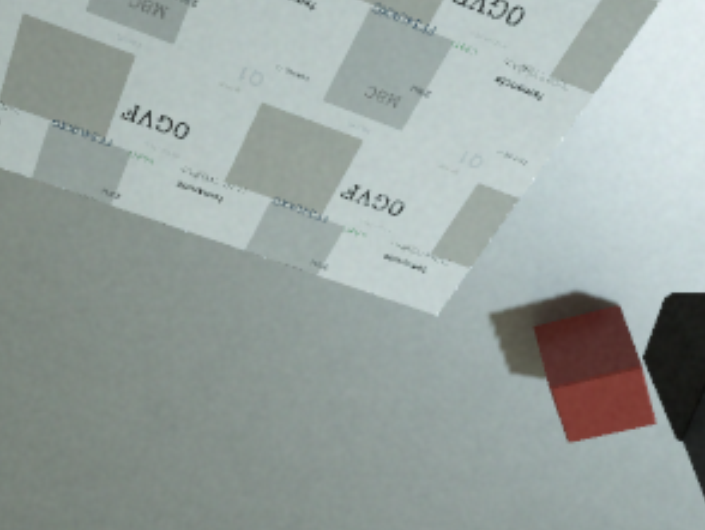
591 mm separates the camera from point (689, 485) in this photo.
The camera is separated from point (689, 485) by 591 mm.
